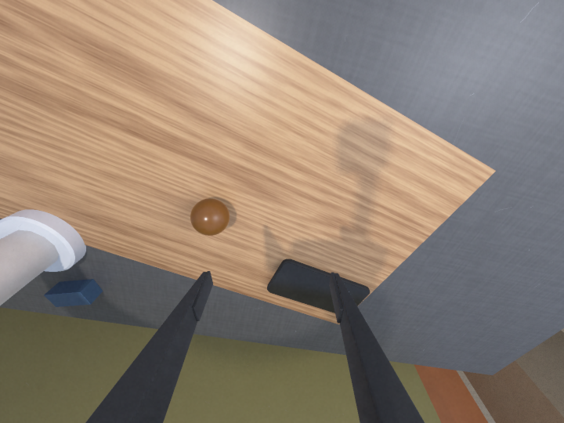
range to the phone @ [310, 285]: 31.8 cm.
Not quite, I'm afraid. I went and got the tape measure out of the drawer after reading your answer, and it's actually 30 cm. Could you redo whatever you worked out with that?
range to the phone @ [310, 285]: 30 cm.
